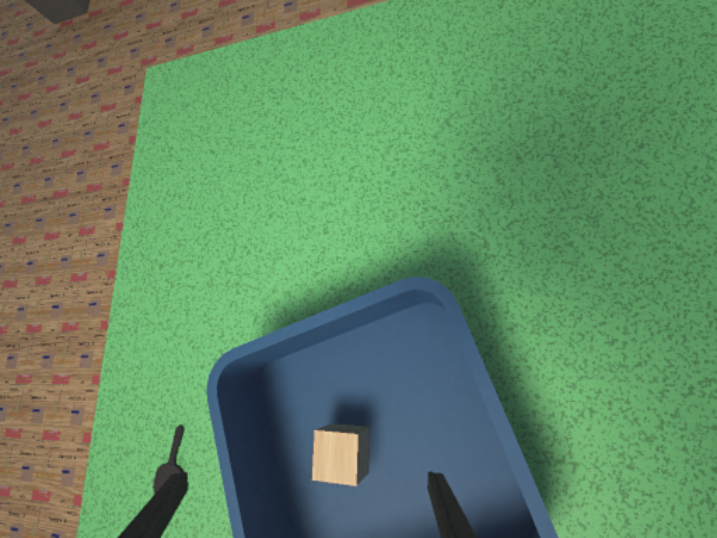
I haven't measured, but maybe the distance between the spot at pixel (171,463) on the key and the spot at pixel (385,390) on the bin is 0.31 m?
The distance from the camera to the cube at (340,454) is 0.245 m.
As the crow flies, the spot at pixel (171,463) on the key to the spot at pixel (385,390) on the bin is 0.191 m.
